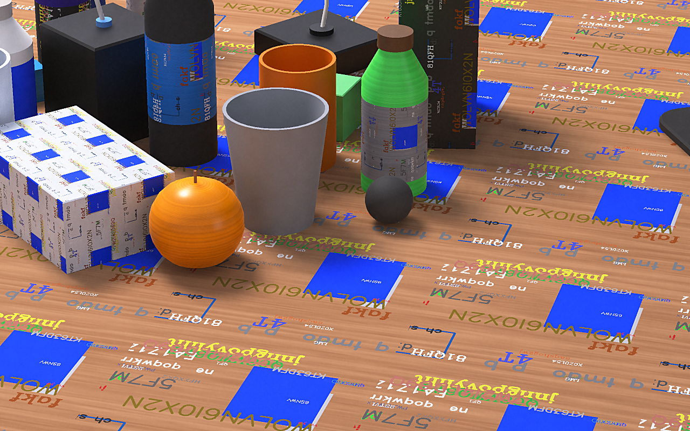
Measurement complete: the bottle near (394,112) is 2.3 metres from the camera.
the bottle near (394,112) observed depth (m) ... 2.3
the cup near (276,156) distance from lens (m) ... 2.2
